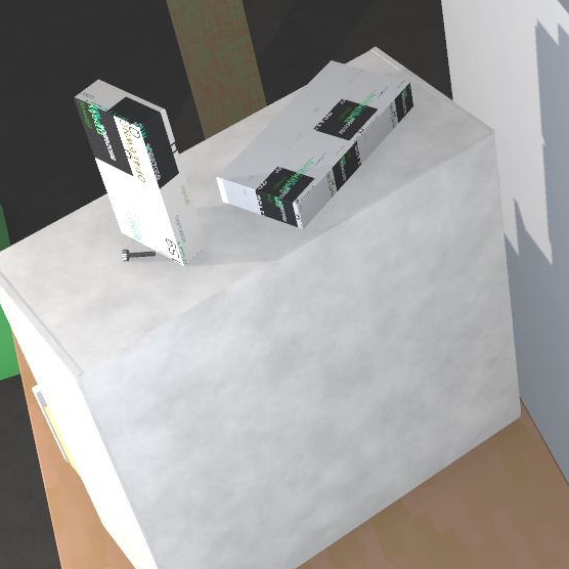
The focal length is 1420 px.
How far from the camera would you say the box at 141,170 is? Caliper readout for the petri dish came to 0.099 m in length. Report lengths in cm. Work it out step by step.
Actual span ≈ 18.0 cm
Opposite edges: (113, 86), (175, 260)
Span in the image = √((175 - 113)² + (260 - 86)²) = 185 px
Distance from the camera = focal length · actual span / span in the image = 1420 · 18.0 / 185 = 138.2 cm
